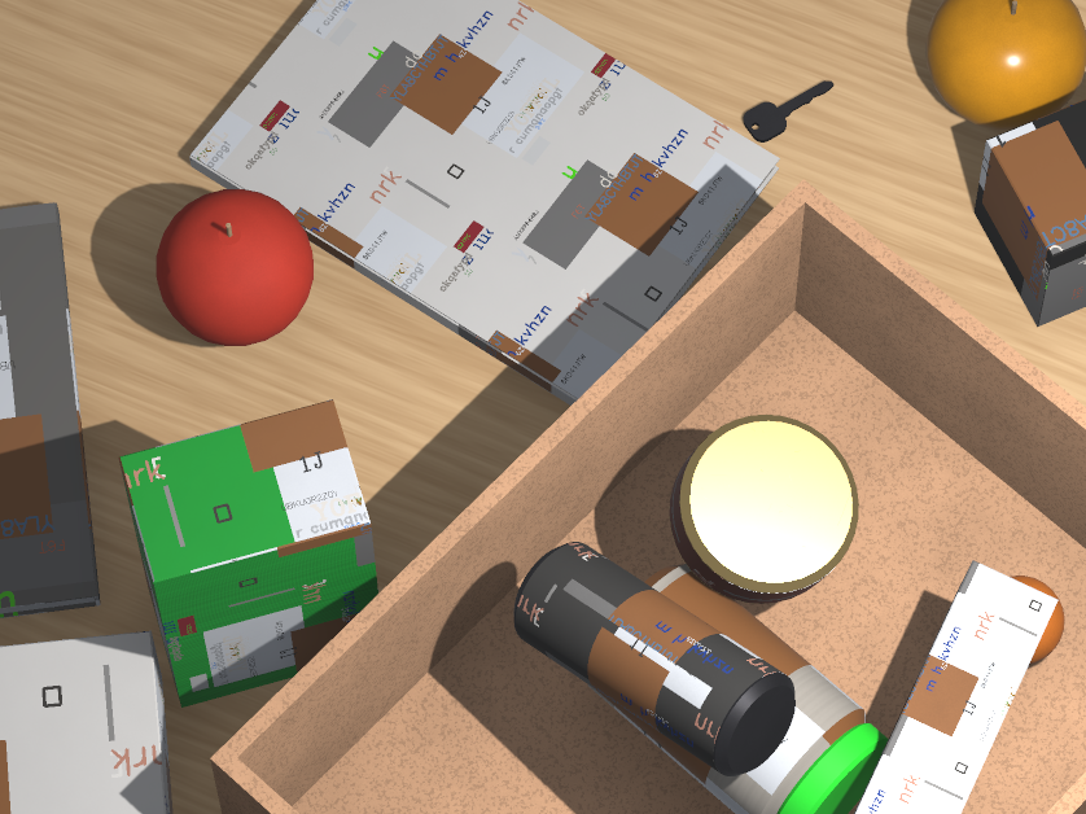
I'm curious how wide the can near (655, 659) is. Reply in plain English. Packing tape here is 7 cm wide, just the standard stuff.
Width-wise, the can near (655, 659) comes in at 5 cm.
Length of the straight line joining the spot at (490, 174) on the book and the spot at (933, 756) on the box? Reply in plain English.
Straight-line distance, the spot at (490, 174) on the book to the spot at (933, 756) on the box: 41 cm.
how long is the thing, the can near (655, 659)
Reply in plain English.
The span of the can near (655, 659) along its longest direction is 14 cm.
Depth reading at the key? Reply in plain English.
Measured from the camera, the key is 232 cm away.
